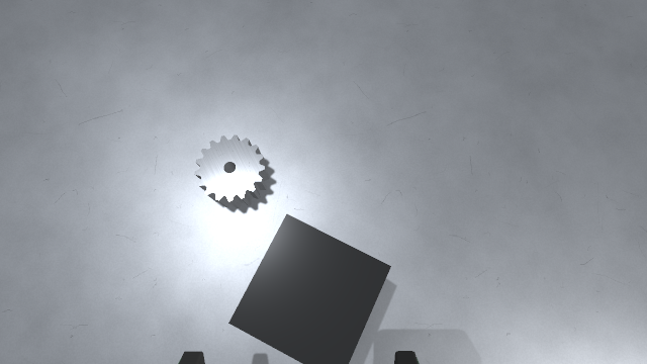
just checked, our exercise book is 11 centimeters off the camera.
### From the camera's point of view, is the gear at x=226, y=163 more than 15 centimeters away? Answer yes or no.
yes

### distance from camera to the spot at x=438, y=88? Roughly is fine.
Relative to the camera, the spot at x=438, y=88 sits at a depth of 23 centimeters.

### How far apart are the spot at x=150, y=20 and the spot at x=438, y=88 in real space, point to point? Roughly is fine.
The segment joining the spot at x=150, y=20 and the spot at x=438, y=88 has a length of 19 centimeters.

